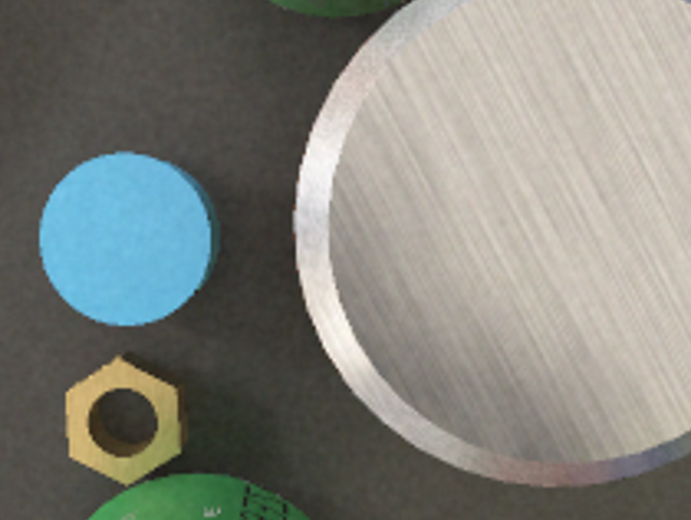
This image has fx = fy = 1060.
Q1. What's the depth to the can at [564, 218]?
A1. Around 12.9 cm

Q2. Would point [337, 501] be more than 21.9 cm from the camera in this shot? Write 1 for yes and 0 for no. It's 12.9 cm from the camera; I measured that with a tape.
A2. 0

